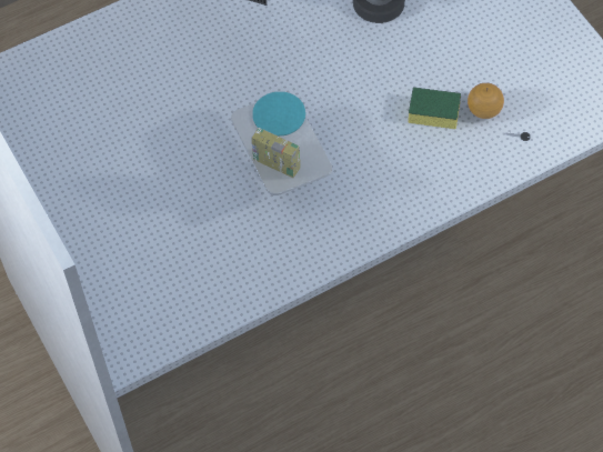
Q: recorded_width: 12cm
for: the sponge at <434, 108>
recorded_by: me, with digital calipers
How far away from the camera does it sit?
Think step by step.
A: Real span = 12.0 cm (from the question)
Opposite edges: (410, 104), (458, 111)
Apparent span = √((458 − 410)² + (111 − 104)²) = 49 px
Focal length ≈ 1580 px
Distance = focal length × real span / apparent span = 1580 × 12.0 / 49 = 386.9 cm
